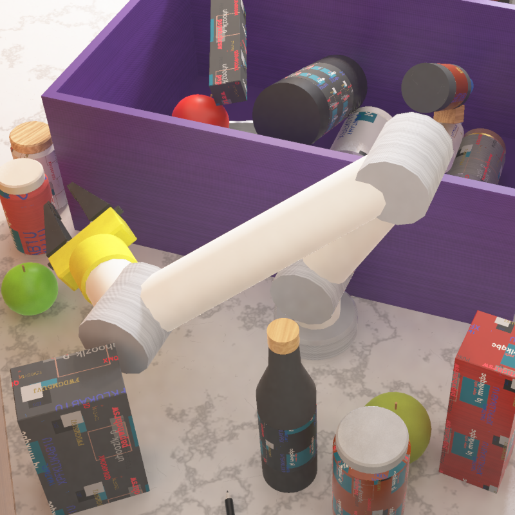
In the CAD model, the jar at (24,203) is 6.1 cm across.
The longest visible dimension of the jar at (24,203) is 13 cm.
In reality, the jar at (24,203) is 6.1 cm wide.
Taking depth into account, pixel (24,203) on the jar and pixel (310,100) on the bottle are 38.1 cm apart.
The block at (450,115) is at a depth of 132.3 cm.
